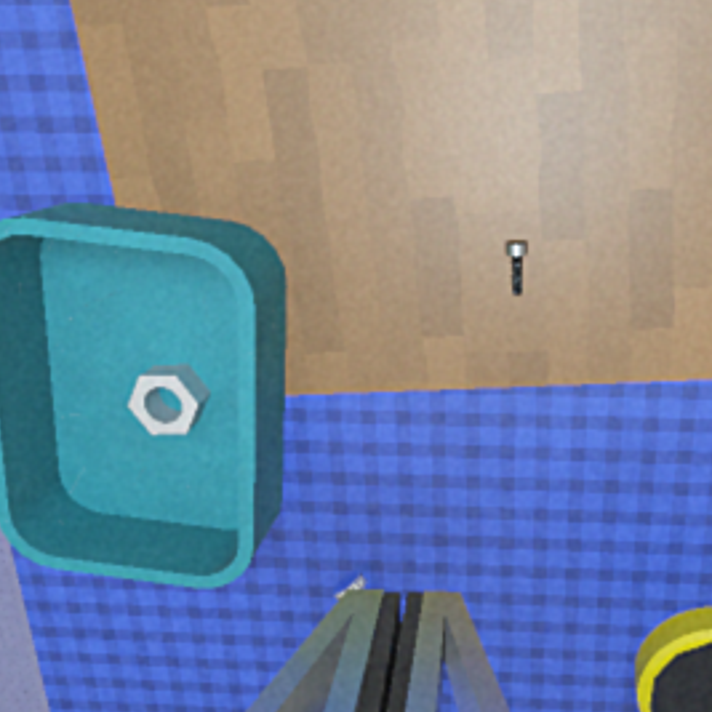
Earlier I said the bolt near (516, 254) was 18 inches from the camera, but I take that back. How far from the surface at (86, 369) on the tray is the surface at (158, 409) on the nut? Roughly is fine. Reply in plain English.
Around 2 inches.
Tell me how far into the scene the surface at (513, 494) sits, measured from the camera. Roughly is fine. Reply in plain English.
Roughly 17 inches.
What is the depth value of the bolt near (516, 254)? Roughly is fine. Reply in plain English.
I'd estimate 14 inches.
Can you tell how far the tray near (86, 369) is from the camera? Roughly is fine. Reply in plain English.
Around 18 inches.
